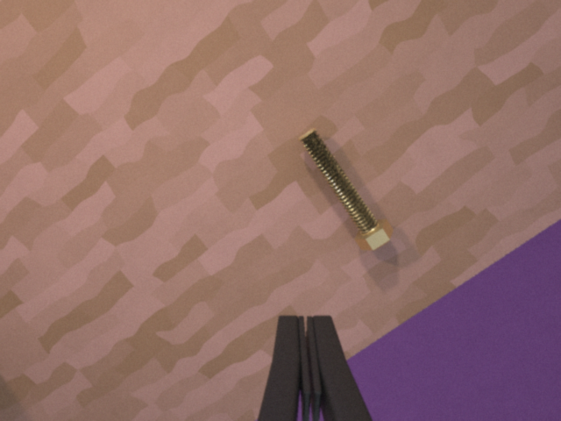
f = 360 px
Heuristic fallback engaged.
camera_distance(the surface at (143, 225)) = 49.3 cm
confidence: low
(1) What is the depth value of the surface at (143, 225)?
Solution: 36.9 cm
